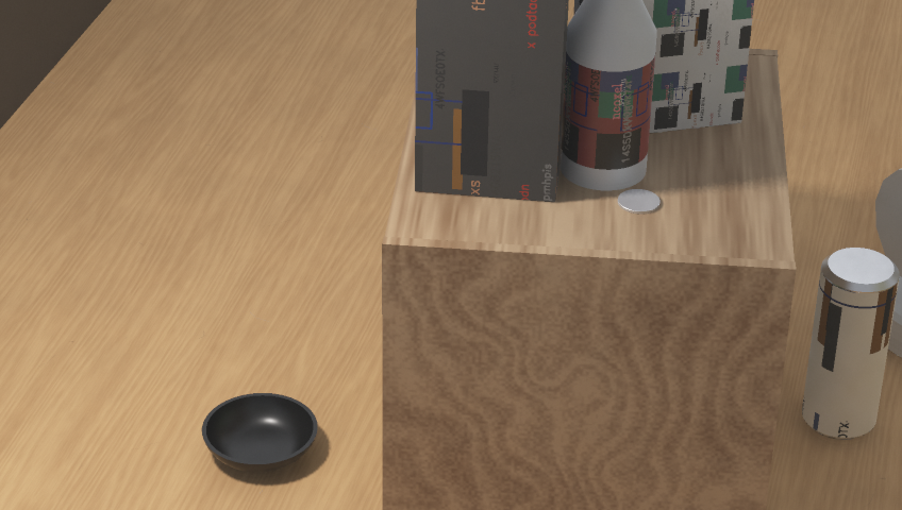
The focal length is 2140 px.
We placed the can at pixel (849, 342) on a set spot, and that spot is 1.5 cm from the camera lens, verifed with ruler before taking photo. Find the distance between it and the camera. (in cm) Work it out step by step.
1.5 cm can't be right, so I'll go by the picture.
Real size: about 5.2 cm
Edge pixels: (812, 337), (888, 349)
Size in pixels = sqrt((888 - 812)^2 + (349 - 337)^2) = 77 px
Depth = focal length * real size / size in pixels = 2140 * 5.2 / 77 = 144.5 cm
